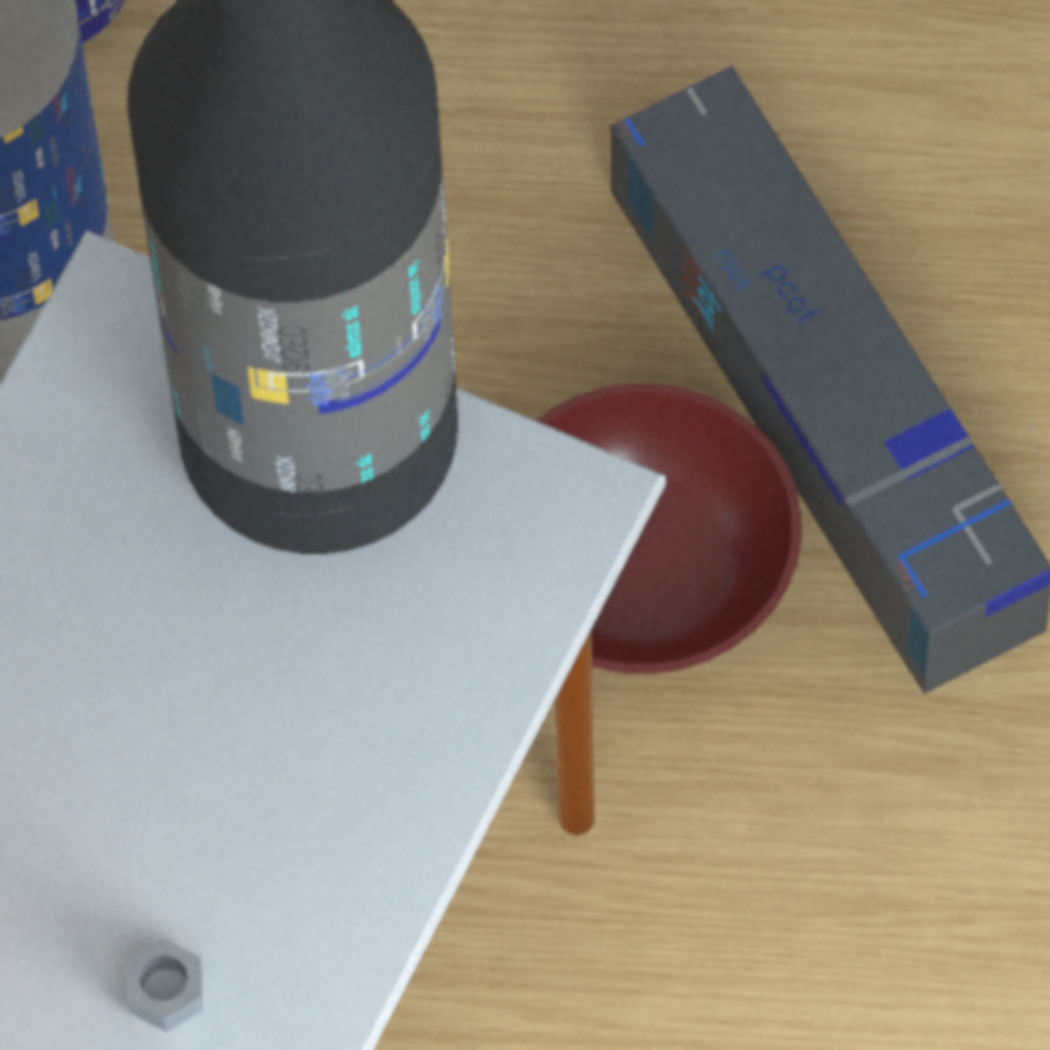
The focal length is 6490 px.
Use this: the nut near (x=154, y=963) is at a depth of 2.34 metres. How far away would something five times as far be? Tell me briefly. That comes to 11.7 metres.
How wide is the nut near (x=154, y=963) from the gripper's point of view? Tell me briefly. 0.03 metres wide.
